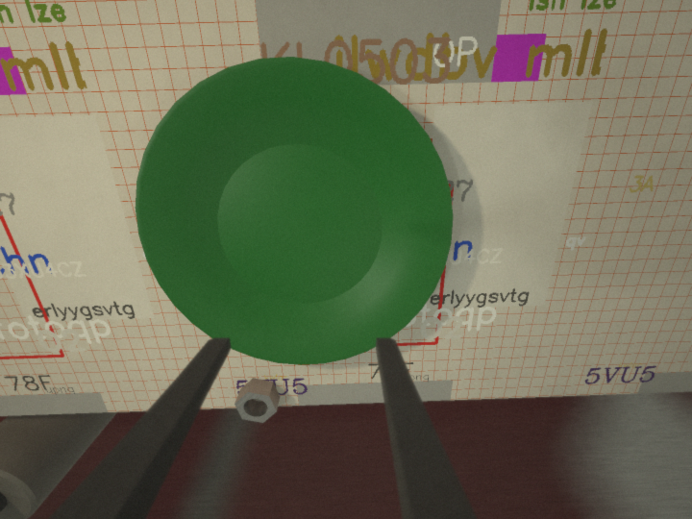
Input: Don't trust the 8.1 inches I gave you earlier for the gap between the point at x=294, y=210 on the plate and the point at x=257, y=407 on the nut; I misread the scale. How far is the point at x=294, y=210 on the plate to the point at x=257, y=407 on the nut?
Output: about 7.3 inches
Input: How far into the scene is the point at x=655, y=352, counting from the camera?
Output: about 10.7 inches
